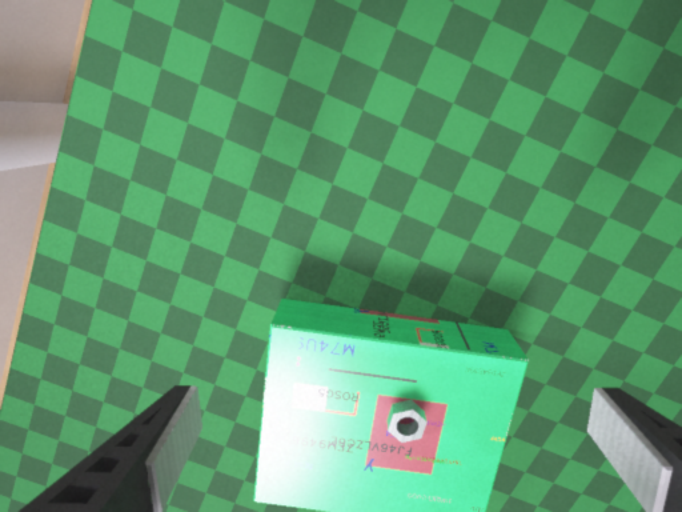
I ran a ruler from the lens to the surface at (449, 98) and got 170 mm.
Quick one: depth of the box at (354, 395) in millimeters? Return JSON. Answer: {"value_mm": 177}
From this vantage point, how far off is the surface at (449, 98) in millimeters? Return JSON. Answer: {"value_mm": 170}
